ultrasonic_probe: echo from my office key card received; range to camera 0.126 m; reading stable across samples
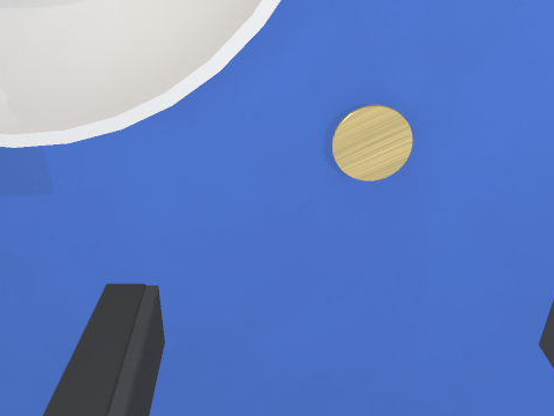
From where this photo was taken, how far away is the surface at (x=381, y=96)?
0.173 m
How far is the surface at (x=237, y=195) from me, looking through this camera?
0.187 m
